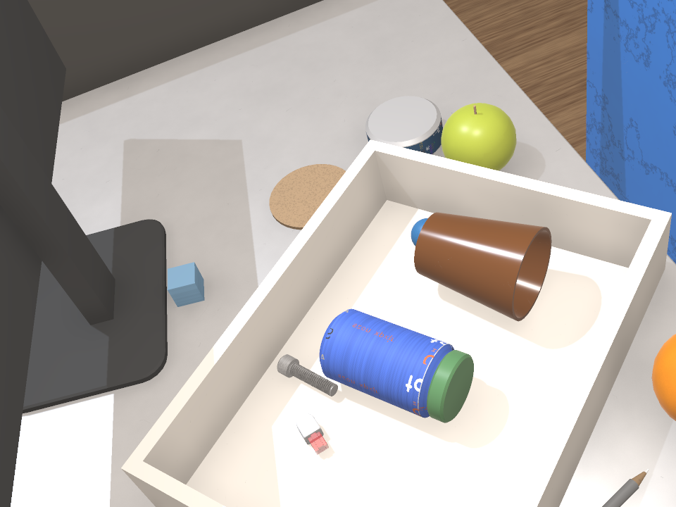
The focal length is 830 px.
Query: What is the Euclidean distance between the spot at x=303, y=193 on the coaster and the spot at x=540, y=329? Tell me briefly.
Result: 31.3 cm
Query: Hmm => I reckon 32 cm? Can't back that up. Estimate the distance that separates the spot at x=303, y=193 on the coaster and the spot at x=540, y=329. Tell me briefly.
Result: About 31.3 cm, straight-line.
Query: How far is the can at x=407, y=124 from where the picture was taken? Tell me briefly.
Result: 90.7 cm, roughly.
